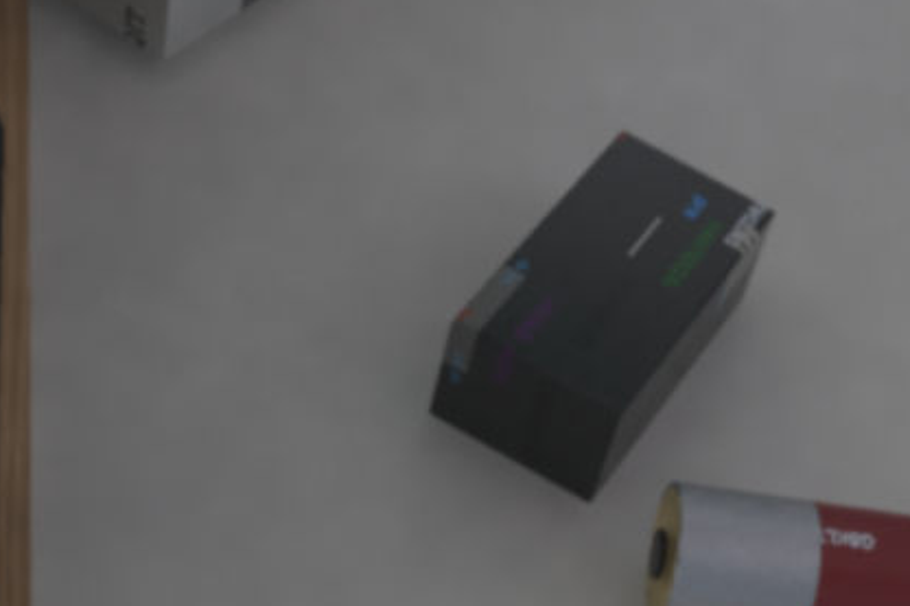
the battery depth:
36 centimeters.
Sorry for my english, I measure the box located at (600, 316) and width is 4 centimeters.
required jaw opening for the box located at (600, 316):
4 centimeters.
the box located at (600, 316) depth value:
38 centimeters.
